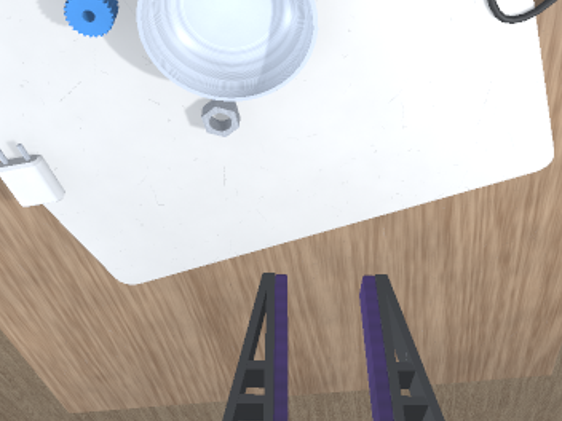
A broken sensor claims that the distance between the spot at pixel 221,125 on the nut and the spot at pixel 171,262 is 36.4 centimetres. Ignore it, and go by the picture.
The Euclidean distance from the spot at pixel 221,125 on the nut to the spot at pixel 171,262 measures 18.2 centimetres.
